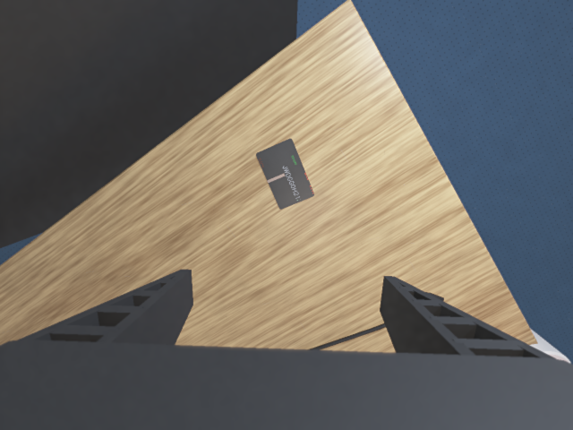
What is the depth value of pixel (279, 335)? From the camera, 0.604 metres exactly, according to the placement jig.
0.604 metres
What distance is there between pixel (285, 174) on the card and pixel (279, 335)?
Around 0.334 metres
